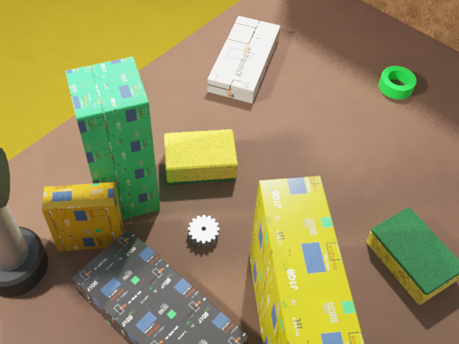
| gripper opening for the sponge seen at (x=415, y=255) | 6.7 centimeters |
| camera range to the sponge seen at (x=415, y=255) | 65.3 centimeters |
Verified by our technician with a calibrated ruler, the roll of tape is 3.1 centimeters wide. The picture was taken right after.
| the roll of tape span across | 3.1 centimeters |
